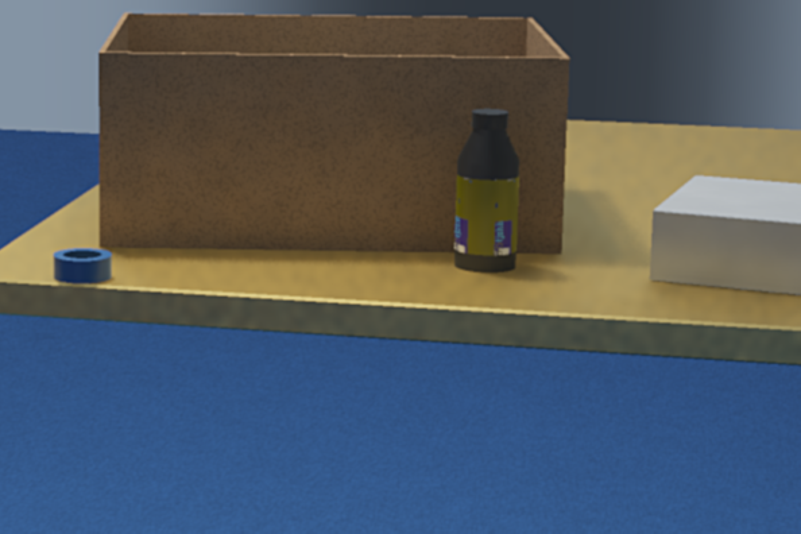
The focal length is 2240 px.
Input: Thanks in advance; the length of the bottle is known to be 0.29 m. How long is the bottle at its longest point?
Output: 0.29 m
